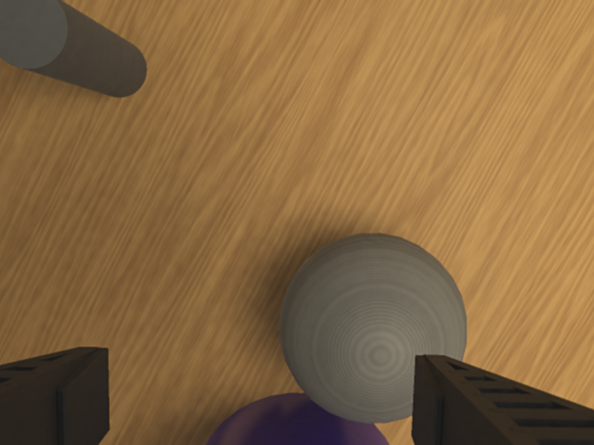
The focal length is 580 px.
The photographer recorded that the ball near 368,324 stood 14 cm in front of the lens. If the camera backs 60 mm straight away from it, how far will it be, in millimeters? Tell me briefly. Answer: Going by the figure you gave, it's 200 mm.
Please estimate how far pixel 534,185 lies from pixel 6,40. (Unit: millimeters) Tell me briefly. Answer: As the crow flies, pixel 534,185 to pixel 6,40 is 154 mm.
